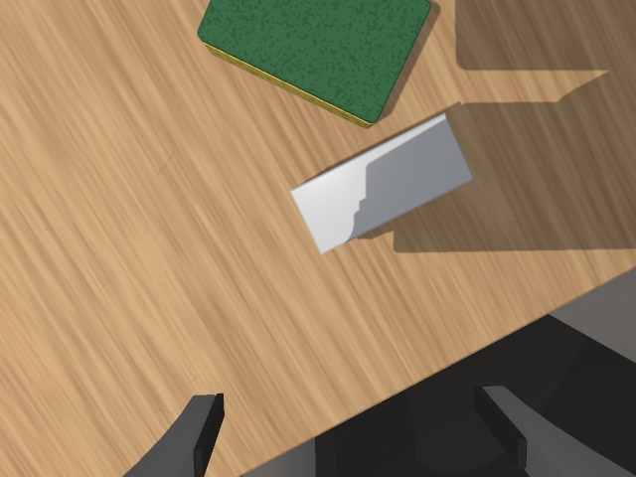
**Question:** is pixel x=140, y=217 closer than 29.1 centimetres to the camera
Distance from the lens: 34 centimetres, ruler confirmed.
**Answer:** nope

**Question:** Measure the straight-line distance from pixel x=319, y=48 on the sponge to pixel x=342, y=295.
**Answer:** 17.4 centimetres

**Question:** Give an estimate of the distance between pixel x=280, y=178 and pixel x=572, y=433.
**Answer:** 79.5 centimetres

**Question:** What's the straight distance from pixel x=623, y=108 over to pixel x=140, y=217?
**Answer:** 36.1 centimetres

